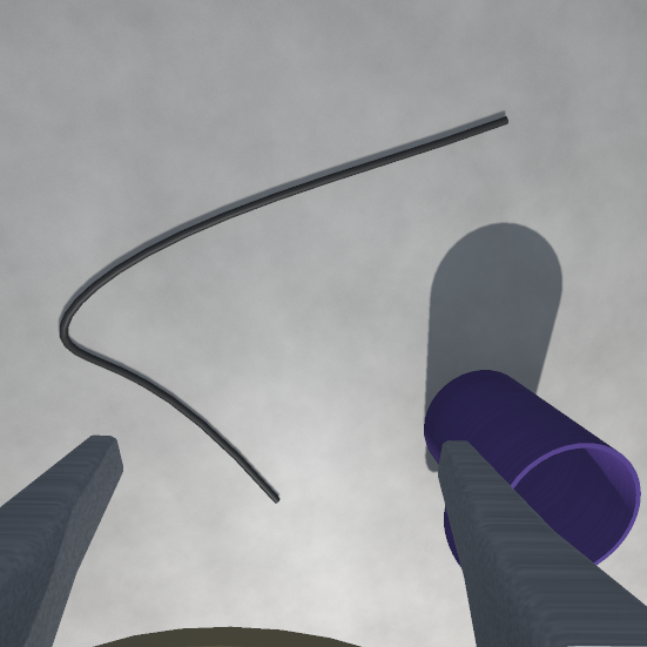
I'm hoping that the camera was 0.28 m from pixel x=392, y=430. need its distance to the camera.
0.372 m
